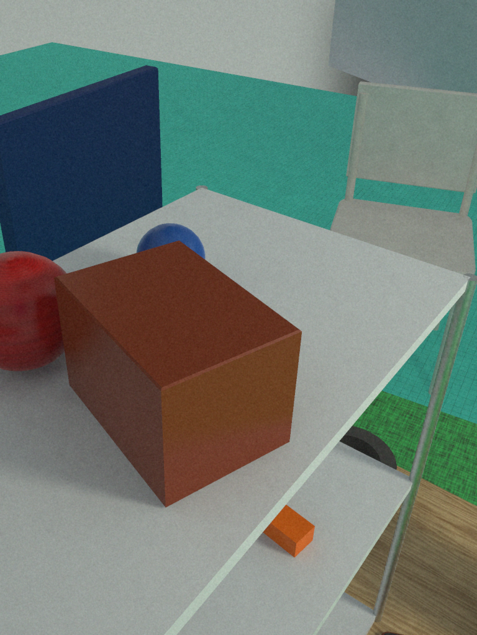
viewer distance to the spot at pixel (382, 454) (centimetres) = 73.5
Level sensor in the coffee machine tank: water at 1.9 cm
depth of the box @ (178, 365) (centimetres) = 23
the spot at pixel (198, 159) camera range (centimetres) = 375.1
